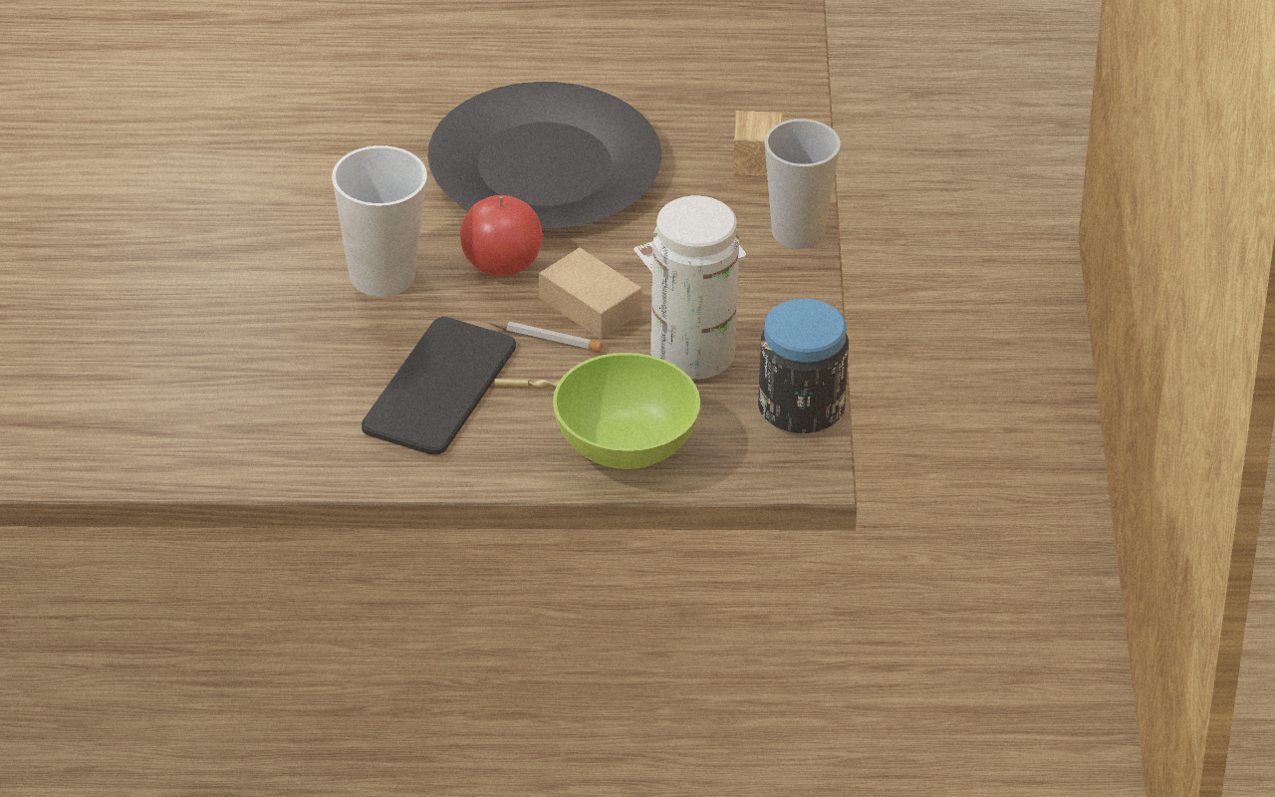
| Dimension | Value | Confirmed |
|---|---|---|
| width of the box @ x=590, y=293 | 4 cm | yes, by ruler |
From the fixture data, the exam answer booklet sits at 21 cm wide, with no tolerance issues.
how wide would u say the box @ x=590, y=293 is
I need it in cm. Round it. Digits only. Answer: 4
